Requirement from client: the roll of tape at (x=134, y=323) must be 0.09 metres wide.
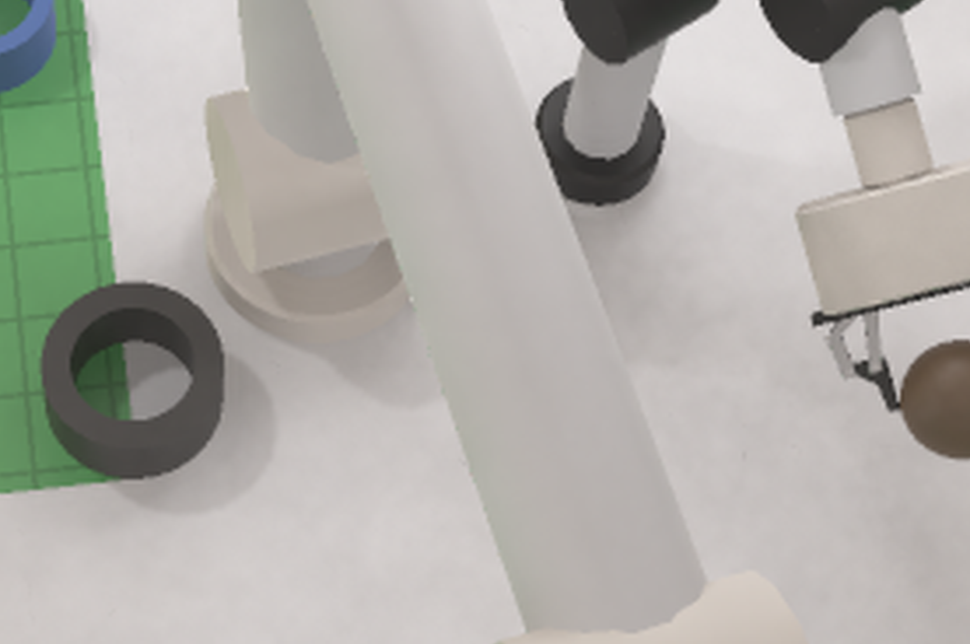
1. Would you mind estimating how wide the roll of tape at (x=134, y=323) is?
0.11 metres
